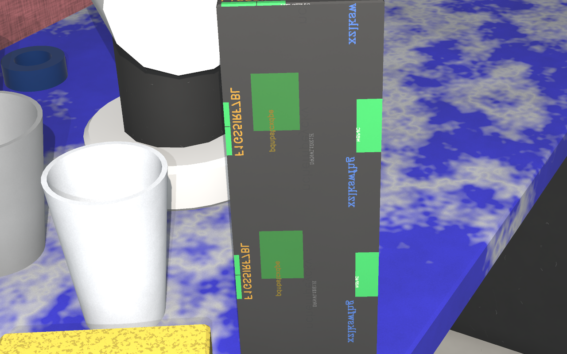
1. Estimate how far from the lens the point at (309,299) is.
The point at (309,299) is at a depth of 48.8 cm.
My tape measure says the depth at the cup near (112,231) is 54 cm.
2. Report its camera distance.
Relative to the camera, the cup near (112,231) sits at a depth of 54 cm.
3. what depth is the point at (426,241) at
Measured from the camera, the point at (426,241) is 66.7 cm away.
